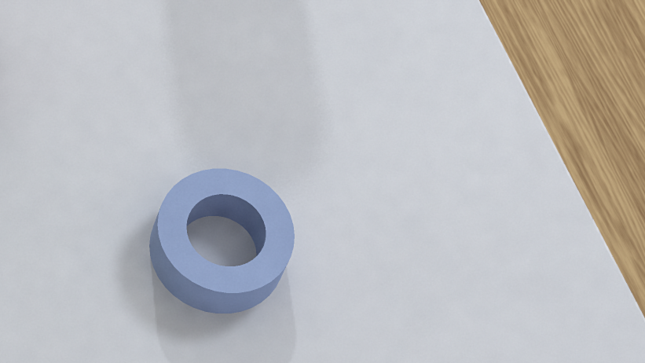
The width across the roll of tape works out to 0.05 meters.
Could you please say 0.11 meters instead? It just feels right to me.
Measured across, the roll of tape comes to 0.05 meters.
